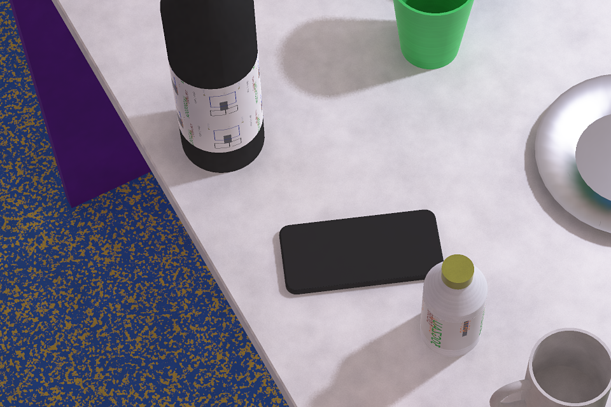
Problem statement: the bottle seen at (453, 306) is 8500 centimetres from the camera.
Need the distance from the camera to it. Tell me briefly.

Roughly 154 centimetres. The 8500 centimetres figure must have the wrong number or unit.

